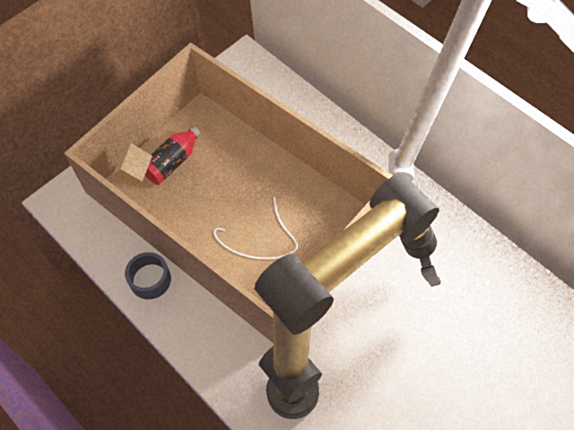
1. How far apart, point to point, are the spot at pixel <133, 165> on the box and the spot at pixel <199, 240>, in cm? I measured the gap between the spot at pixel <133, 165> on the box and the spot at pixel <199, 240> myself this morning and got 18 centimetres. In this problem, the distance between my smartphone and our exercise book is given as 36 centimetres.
It comes to 18 centimetres.
